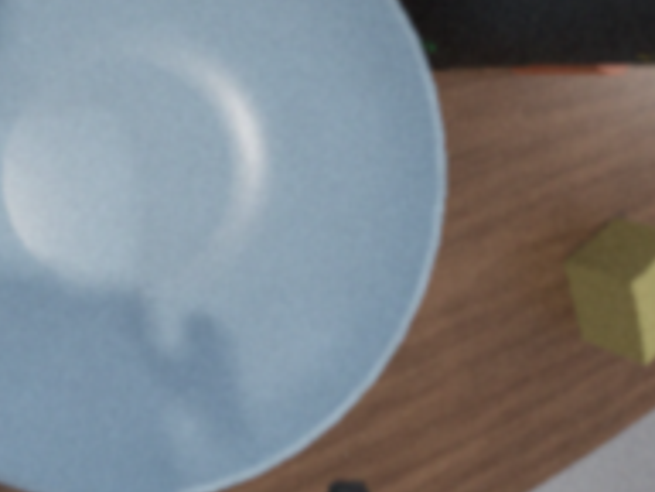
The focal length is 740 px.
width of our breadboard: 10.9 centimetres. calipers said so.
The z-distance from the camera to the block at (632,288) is 30.6 centimetres.
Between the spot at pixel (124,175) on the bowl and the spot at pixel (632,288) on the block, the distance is 21.4 centimetres.
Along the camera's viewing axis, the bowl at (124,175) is 23.2 centimetres out.
